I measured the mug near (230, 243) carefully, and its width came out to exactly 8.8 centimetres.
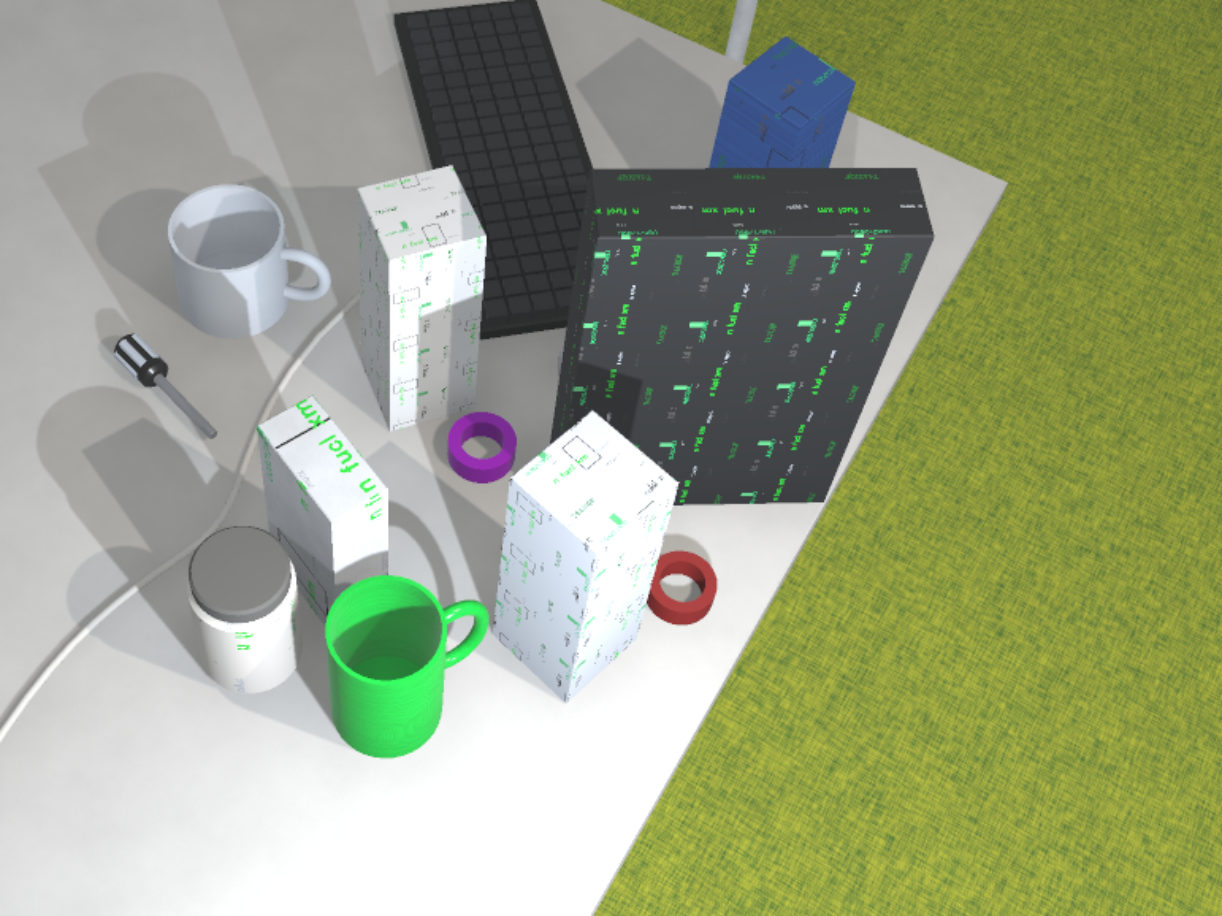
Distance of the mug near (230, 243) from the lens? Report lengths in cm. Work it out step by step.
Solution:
True span ≈ 8.8 cm, as given
Edge pixels: (177, 291), (284, 229)
Apparent span = √((284 - 177)² + (291 - 229)²) = 124 px
Focal length ≈ 1660 px
Distance = focal length × true span / apparent span = 1660 × 8.8 / 124 = 117.8 cm
